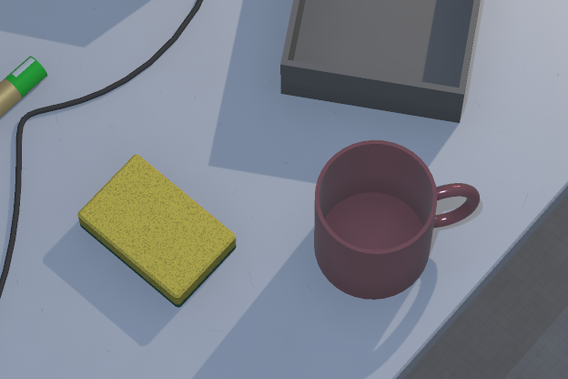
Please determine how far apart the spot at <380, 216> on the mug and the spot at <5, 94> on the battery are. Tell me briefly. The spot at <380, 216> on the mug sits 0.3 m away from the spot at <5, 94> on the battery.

According to the information above, 0.3 m.

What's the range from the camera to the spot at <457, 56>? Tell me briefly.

The camera is 1.8 m from the spot at <457, 56>.

